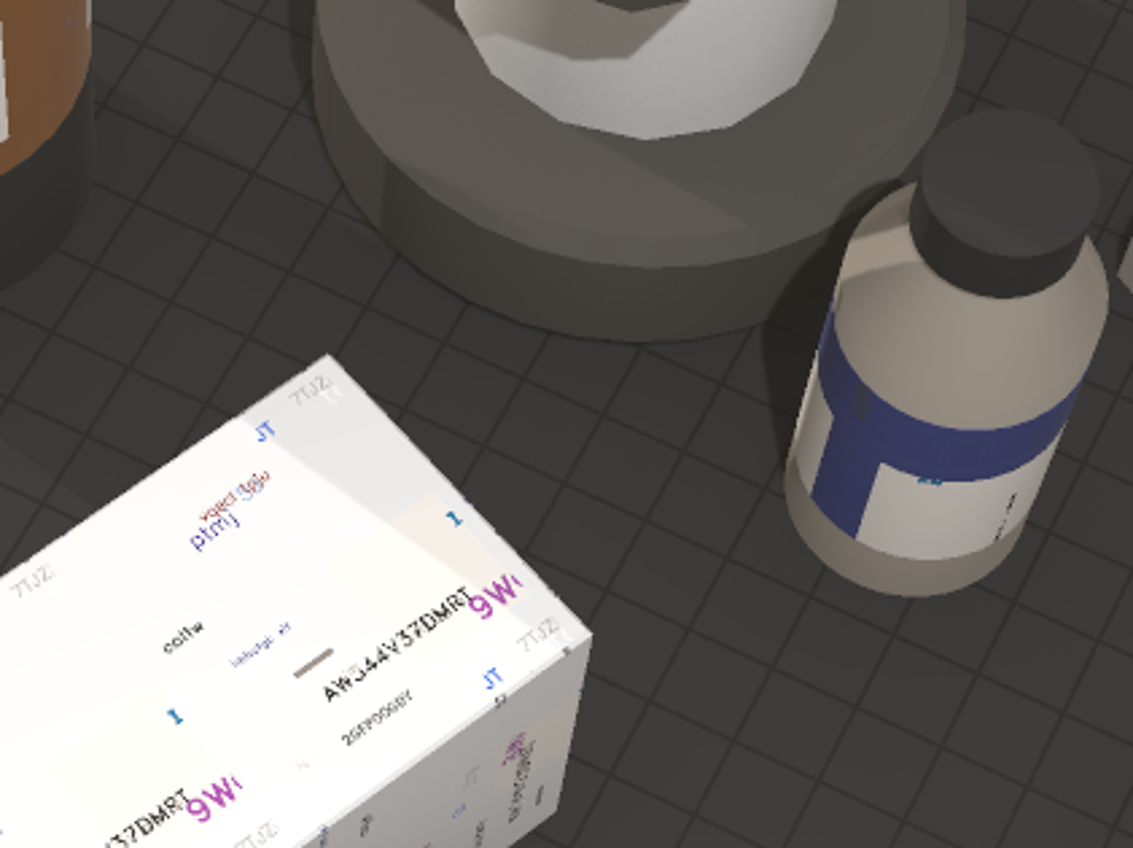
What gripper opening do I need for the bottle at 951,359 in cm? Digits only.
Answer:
4.6
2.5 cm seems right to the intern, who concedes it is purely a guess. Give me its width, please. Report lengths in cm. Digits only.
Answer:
4.6
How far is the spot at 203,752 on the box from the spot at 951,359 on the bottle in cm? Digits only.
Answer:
14.9
